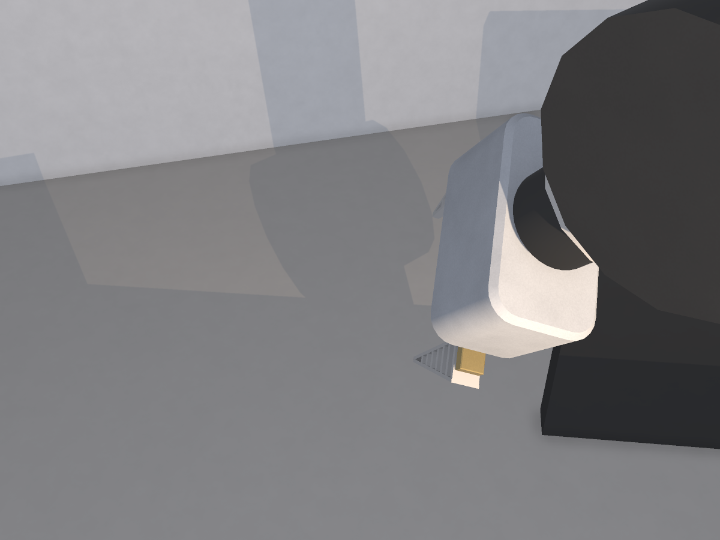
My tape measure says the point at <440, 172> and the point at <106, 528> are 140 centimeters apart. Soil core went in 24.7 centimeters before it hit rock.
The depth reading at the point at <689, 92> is 18.3 centimeters.
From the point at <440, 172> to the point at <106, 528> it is 140 centimeters.
